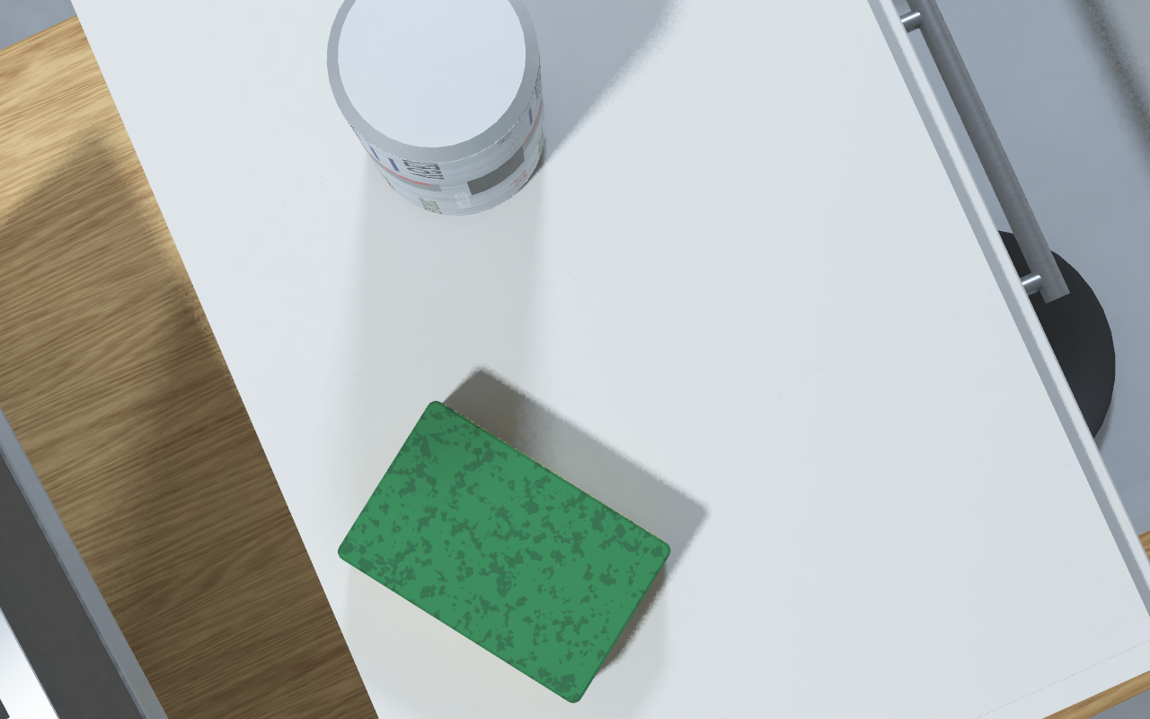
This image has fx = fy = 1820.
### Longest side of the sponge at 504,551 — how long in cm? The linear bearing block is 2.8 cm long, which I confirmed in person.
9.9 cm

